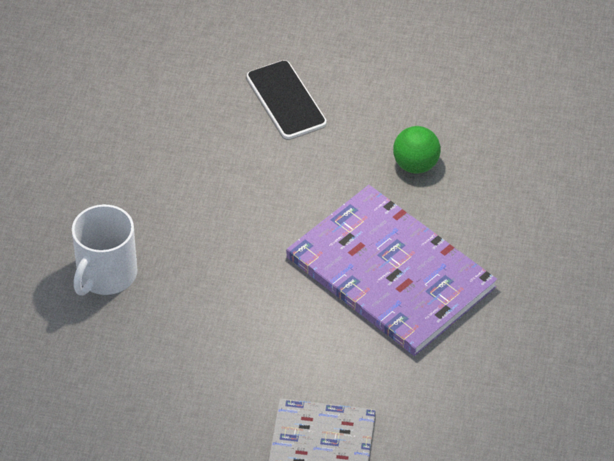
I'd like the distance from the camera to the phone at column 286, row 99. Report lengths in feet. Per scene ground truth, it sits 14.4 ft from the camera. 14.4 ft from the camera.
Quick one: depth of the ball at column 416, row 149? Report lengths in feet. Depth: 13.8 ft.
